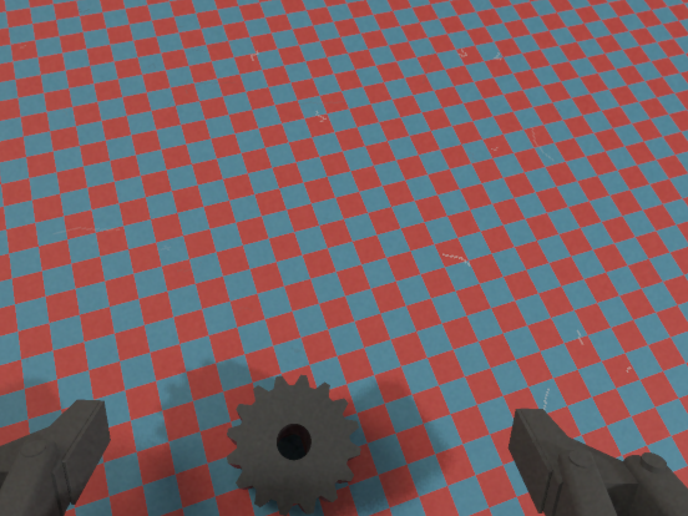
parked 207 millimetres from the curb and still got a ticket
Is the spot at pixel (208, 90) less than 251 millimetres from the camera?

yes

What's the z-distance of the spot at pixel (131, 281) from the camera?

That's 165 millimetres.

